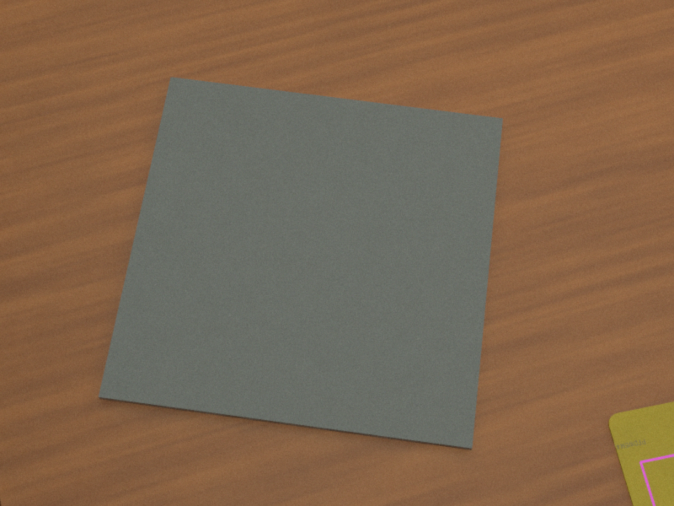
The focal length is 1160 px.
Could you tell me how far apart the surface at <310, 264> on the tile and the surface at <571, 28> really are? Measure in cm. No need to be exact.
The vector from the surface at <310, 264> on the tile to the surface at <571, 28> has a length of 12 cm.

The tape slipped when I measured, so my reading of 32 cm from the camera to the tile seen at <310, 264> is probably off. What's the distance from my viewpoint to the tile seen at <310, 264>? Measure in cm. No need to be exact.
Along the camera's viewing axis, the tile seen at <310, 264> is 34 cm out.

